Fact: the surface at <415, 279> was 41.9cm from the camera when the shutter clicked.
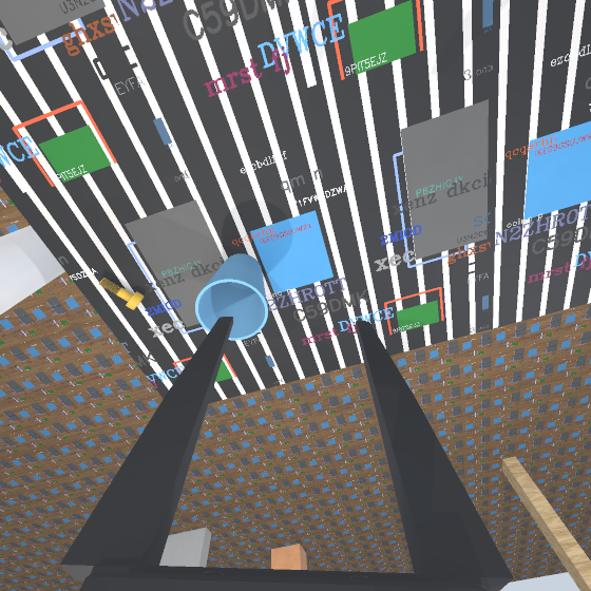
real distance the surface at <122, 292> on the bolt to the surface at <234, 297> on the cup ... 14.6cm.
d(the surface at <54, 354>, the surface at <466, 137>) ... 182.7cm.
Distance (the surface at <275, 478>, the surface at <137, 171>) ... 221.7cm.
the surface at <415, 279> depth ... 41.9cm.
